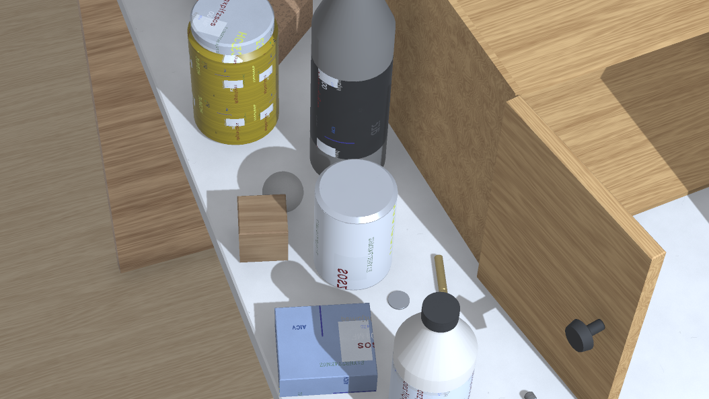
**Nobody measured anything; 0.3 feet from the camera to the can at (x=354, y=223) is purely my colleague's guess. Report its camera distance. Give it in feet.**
Somewhere near 4.3 feet.

